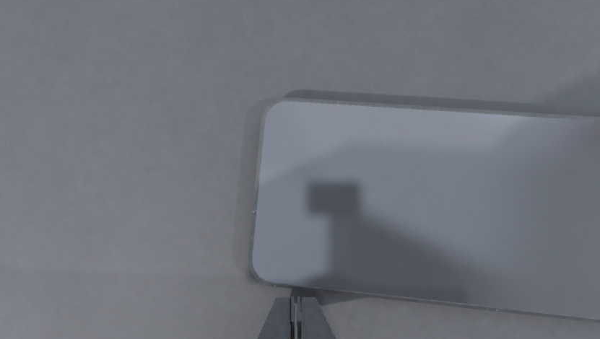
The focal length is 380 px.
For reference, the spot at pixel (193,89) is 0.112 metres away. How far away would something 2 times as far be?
It works out to 0.224 metres.
